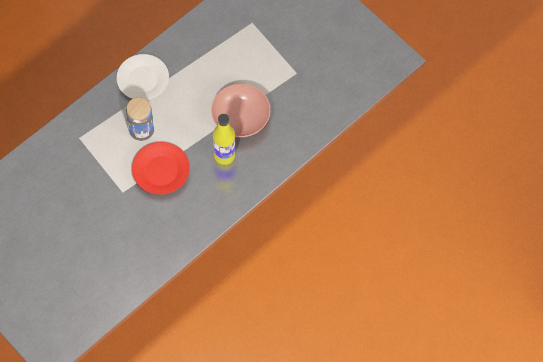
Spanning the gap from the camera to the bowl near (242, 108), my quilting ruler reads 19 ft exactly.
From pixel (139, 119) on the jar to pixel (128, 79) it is 1 ft.
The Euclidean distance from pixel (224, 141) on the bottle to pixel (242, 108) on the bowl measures 1 ft.
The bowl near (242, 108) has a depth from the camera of 19 ft.
